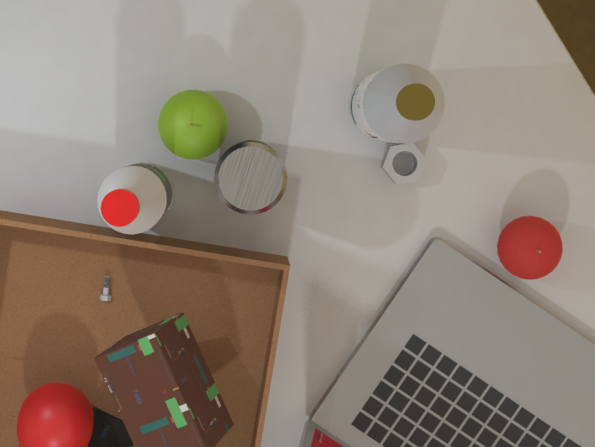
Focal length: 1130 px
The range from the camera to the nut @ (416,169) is 112.7 cm.
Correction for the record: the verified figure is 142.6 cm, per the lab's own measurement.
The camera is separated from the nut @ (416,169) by 142.6 cm.
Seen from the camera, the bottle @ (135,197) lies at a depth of 115.5 cm.
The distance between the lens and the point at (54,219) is 143.3 cm.
